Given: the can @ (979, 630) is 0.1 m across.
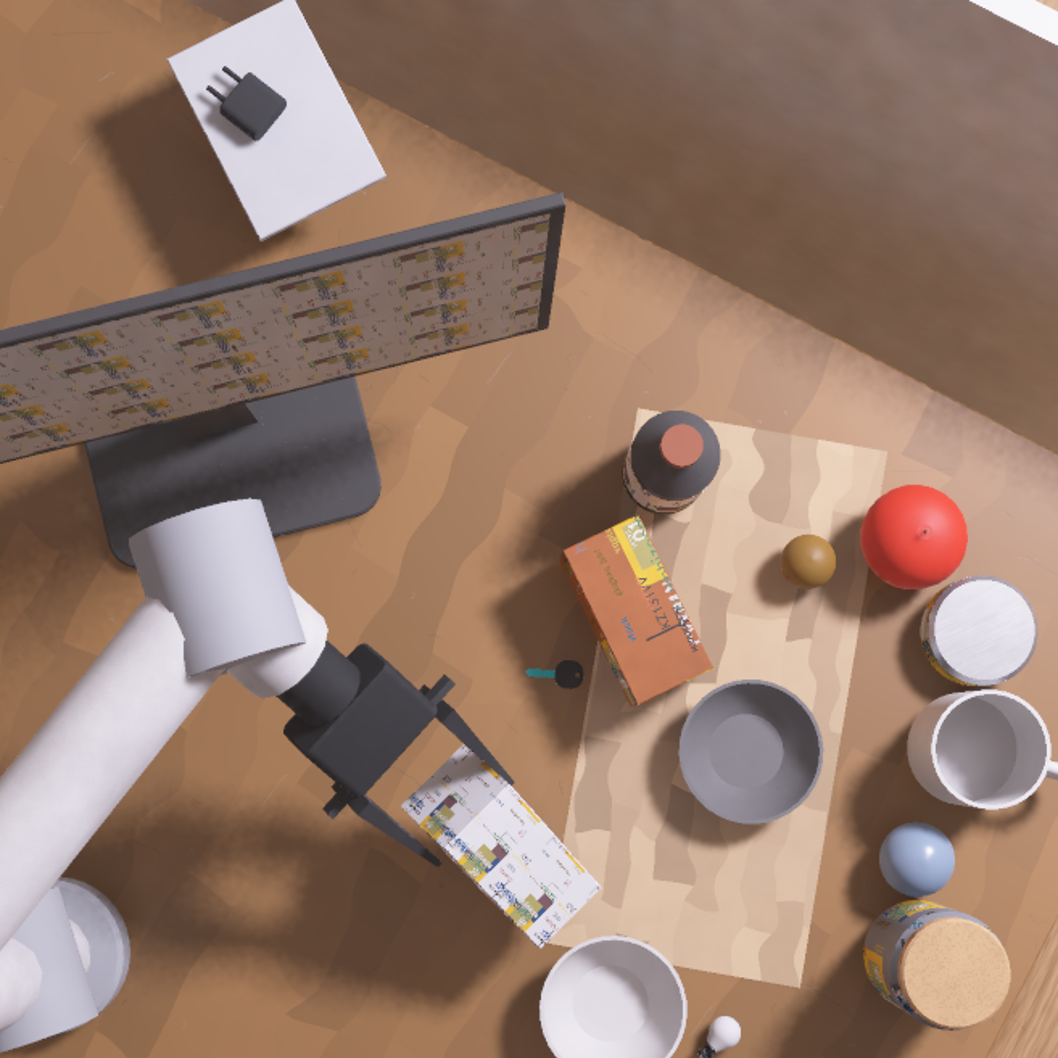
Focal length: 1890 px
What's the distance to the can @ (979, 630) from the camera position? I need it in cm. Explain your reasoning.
True size = 10.0 cm (your figure)
Edge pixels: (921, 630), (1037, 630)
Apparent size = 1037 - 921 = 116 px
Depth = focal length · true size / apparent size = 1890 · 10.0 / 116 = 162.9 cm
